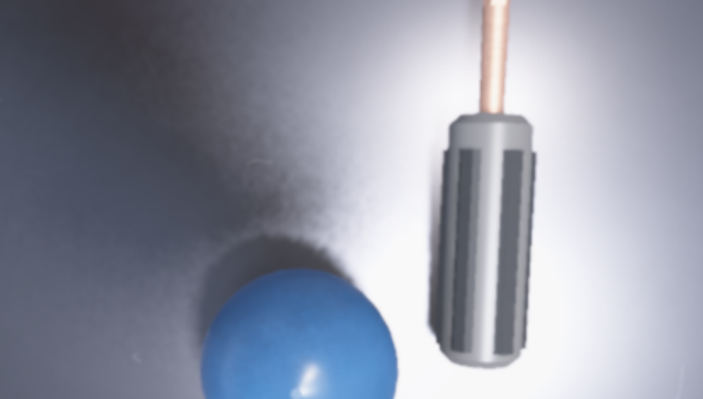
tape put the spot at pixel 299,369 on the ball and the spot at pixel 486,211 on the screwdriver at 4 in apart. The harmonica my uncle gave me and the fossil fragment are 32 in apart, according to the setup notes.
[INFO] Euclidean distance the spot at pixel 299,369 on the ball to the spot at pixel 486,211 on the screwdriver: 4 in
